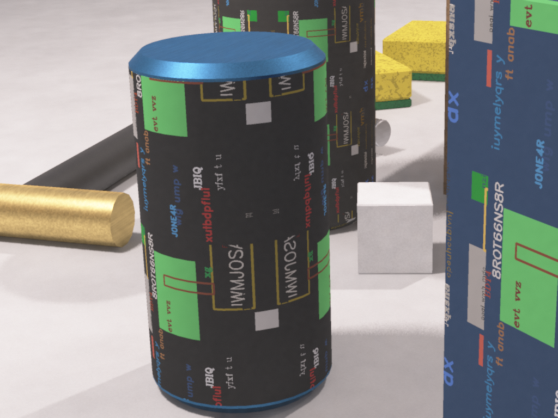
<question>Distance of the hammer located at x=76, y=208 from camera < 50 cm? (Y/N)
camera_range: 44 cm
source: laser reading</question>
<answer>Y</answer>
